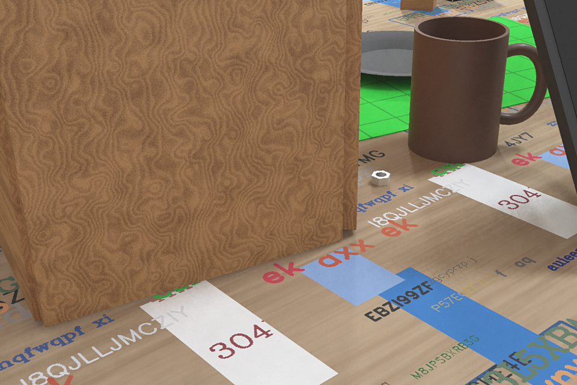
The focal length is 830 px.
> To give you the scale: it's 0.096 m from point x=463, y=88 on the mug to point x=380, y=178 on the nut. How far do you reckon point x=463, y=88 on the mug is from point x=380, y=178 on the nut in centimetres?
9.6 centimeters, as you mentioned.
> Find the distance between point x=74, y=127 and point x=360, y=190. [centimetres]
25.6 centimeters
